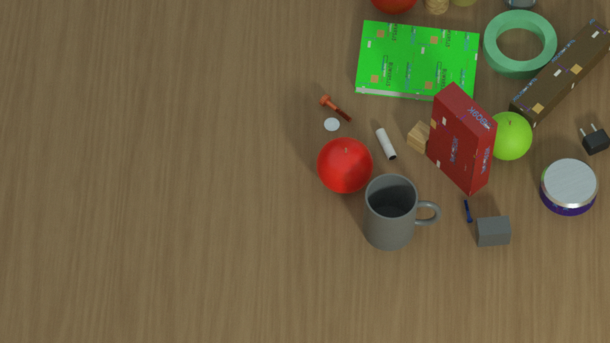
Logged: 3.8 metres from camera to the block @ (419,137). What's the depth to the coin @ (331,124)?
The distance from the camera to the coin @ (331,124) is 3.84 metres.
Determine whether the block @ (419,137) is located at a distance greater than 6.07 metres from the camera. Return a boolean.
false
